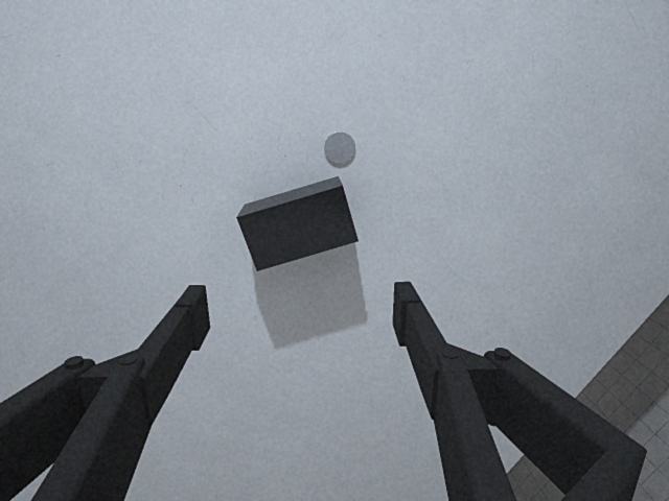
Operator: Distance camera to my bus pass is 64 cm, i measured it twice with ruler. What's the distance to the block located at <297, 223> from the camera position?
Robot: about 26.5 cm
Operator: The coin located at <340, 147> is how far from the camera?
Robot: about 28.7 cm
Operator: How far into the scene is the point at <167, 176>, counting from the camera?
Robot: about 28.7 cm
